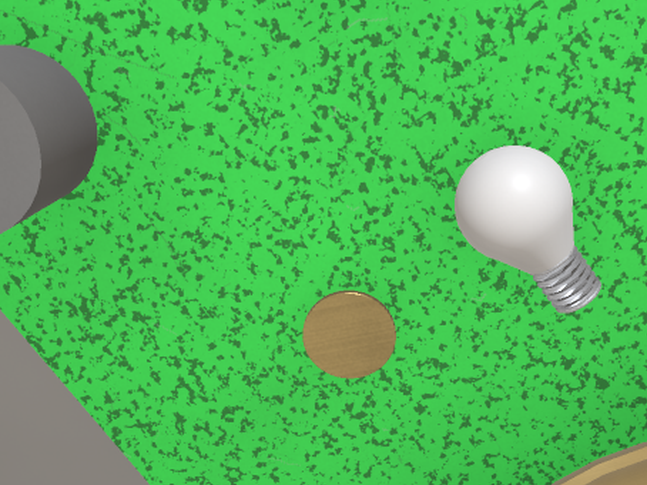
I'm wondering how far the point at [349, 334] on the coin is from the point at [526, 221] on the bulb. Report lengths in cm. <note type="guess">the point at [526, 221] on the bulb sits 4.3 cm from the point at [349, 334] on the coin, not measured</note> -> 5.6
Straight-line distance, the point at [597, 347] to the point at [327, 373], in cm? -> 6.8
